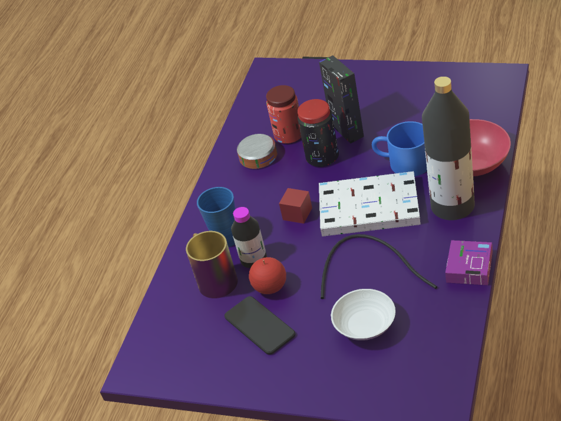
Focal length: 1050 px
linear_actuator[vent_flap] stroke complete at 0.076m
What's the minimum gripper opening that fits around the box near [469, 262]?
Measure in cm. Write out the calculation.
Distance from the camera ≈ 195.5 cm
Opposite edges: (447, 261), (490, 263)
Span in the image = sqrt((490 - 447)^2 + (263 - 261)^2) = 43 px
Actual span = distance from the camera * span in the image / focal length = 195.5 * 43 / 1050 = 8.0 cm
